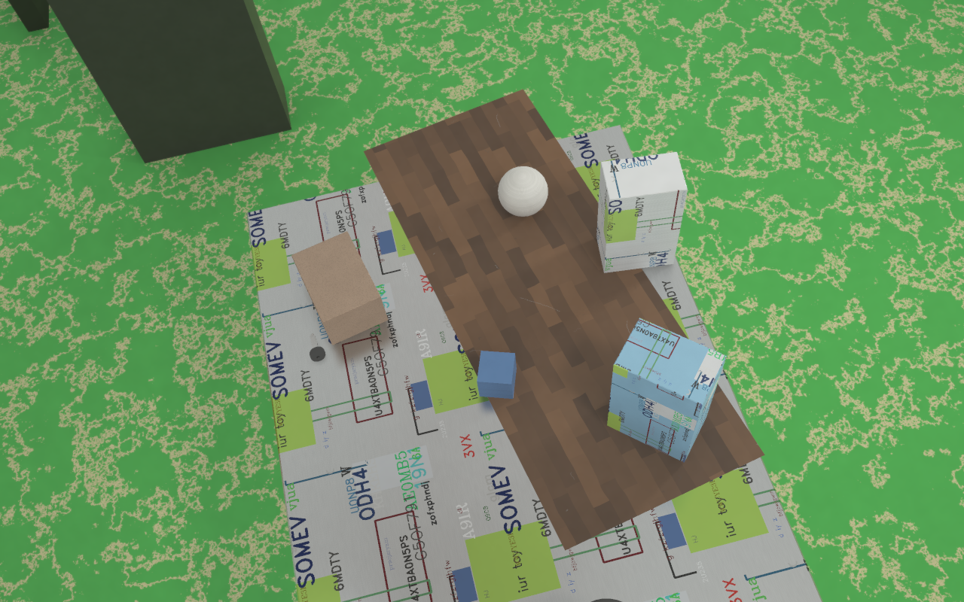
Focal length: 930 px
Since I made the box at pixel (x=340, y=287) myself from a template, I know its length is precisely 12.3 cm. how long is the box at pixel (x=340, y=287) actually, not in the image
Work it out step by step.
Actual size: about 12.3 cm (your figure)
Answer: 12.3 cm
